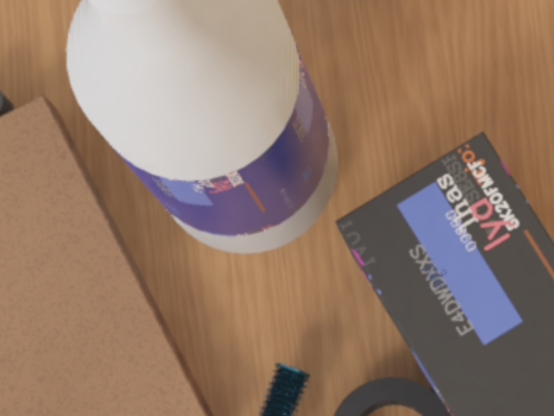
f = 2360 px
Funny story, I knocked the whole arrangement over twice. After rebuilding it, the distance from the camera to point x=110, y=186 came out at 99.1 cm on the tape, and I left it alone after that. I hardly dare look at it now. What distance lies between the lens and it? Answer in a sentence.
Point x=110, y=186 has a depth from the camera of 99.1 cm.

